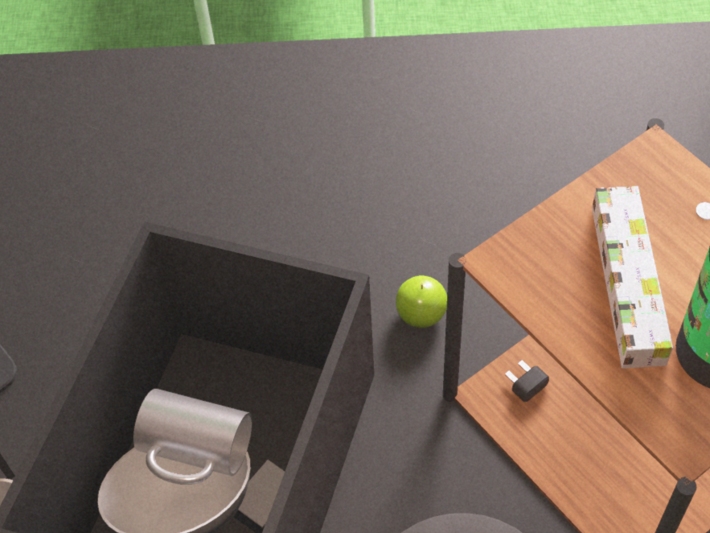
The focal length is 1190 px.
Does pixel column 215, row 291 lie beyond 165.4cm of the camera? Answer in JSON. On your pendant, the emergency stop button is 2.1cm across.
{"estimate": false}
